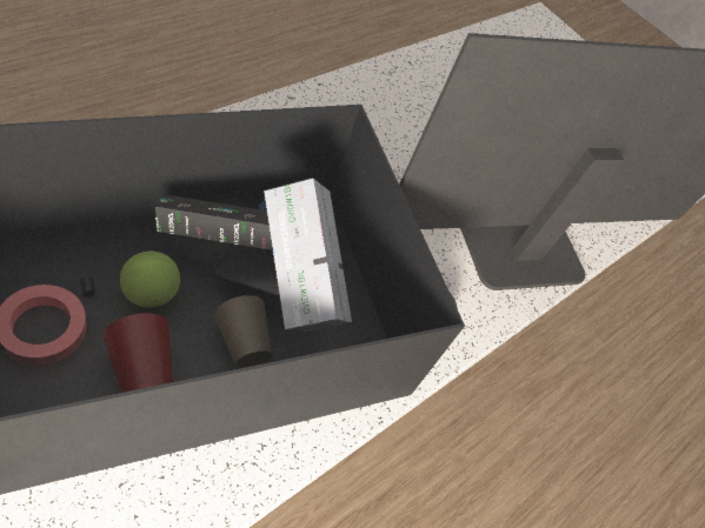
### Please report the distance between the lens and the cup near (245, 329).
0.938 m

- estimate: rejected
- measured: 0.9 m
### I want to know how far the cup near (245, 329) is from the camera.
0.9 m

